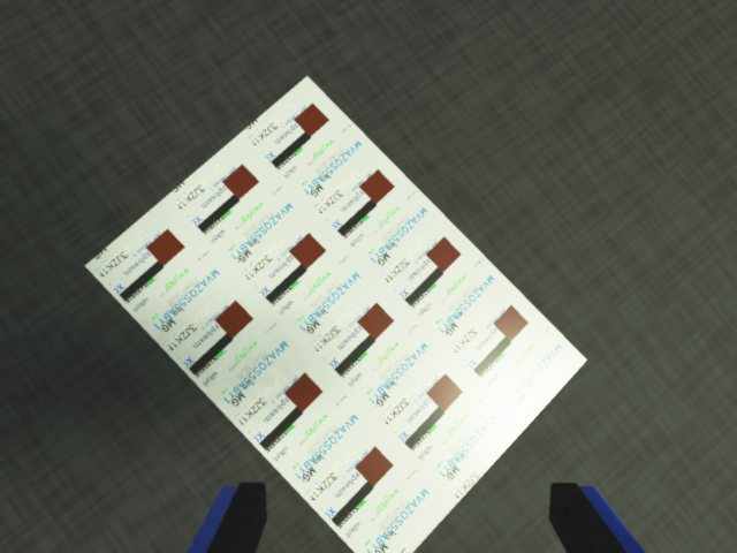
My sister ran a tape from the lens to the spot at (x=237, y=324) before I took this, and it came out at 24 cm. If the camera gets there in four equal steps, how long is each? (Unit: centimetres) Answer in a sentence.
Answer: That comes to 6 cm.
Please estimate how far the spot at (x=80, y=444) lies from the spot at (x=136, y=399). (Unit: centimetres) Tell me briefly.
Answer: Straight line: 3.5 cm.
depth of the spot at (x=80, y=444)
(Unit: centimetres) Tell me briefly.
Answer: 22.7 cm.
